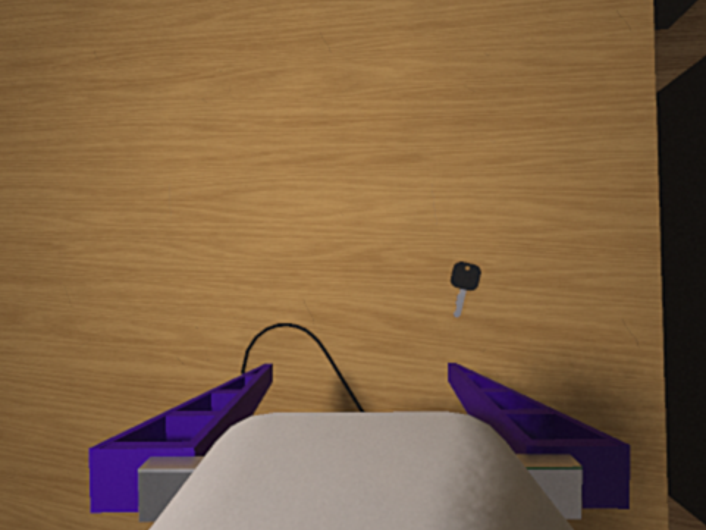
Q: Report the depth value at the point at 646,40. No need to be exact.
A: About 0.25 metres.
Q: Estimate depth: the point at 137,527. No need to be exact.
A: About 0.31 metres.
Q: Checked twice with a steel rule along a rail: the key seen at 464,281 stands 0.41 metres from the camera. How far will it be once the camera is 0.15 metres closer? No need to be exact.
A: 0.26 metres.
